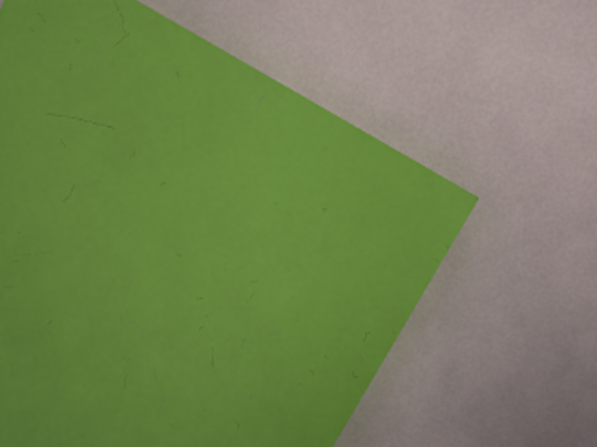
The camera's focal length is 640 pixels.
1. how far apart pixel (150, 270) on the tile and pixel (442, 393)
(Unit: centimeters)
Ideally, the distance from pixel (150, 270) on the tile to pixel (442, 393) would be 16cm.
It comes to 6.9cm.
